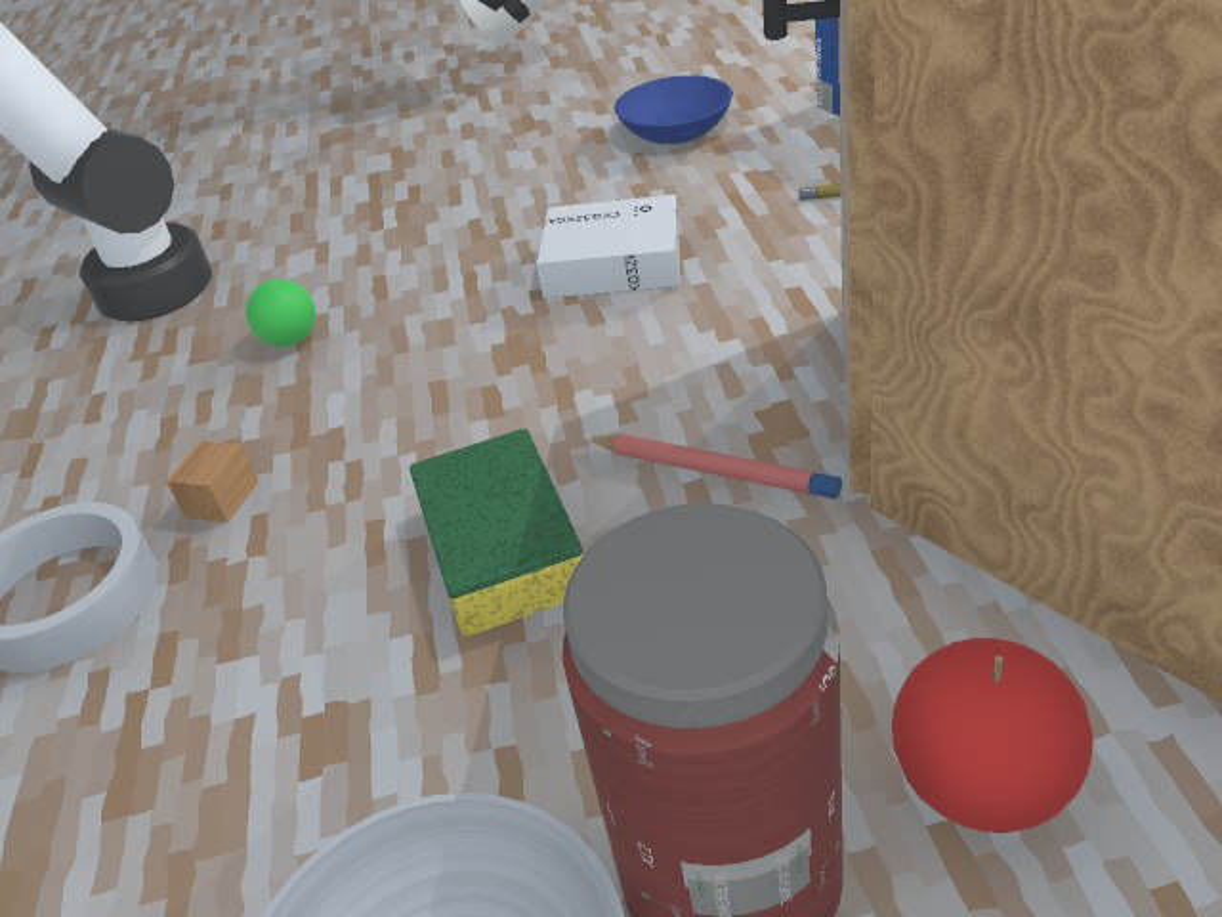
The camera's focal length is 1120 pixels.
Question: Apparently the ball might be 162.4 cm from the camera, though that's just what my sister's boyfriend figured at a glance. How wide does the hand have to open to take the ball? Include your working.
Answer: Depth: about 69.8 cm
Opposite edges: (247, 312), (314, 312)
Size in pixels = 314 - 247 = 67 px
Actual size = depth * size in pixels / focal length = 69.8 * 67 / 1120 = 4.2 cm
